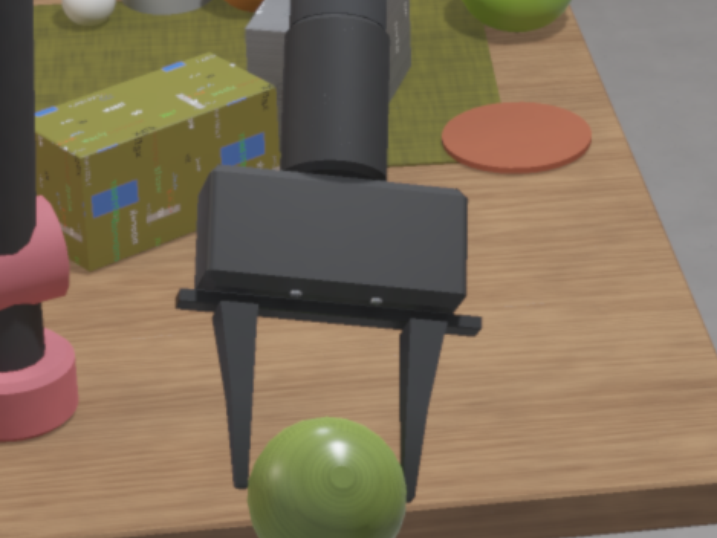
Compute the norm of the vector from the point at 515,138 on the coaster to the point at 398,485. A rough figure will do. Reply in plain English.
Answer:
~0.7 m
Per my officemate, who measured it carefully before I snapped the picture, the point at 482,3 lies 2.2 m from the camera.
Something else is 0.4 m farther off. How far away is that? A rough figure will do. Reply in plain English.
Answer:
That would be 2.6 m.
